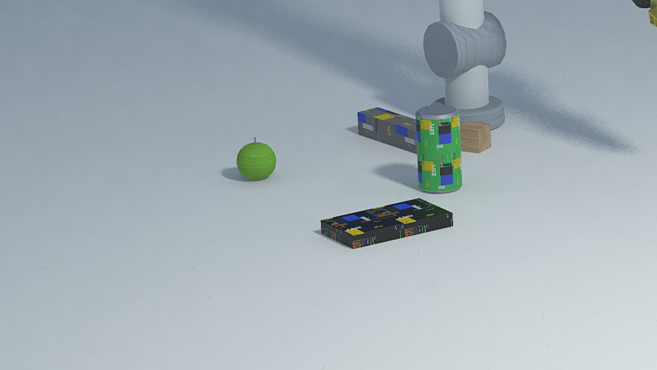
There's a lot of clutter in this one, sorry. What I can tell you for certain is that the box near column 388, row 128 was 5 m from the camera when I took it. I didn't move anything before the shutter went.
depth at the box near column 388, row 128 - 5 m
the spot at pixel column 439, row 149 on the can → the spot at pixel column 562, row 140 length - 0.33 m
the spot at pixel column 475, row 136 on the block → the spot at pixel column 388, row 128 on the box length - 0.15 m
